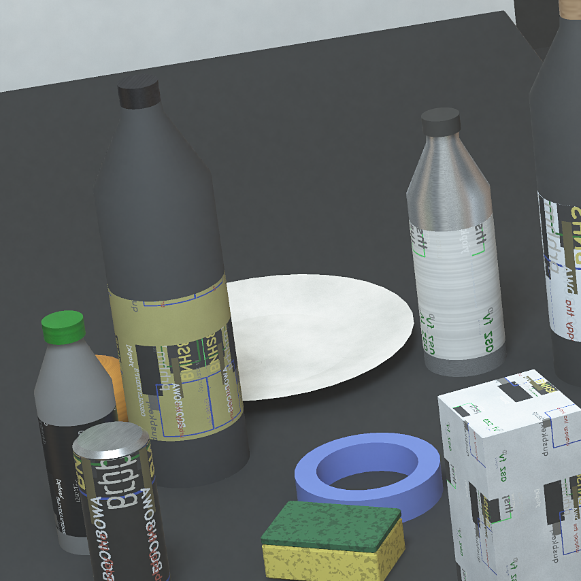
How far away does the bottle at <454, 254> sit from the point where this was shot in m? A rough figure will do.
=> Close to 2.4 metres.
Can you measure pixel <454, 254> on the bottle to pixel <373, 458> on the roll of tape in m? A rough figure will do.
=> Looks like 0.2 metres.
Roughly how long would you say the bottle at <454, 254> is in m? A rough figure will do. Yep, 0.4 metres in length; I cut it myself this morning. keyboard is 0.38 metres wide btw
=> 0.4 metres end to end.
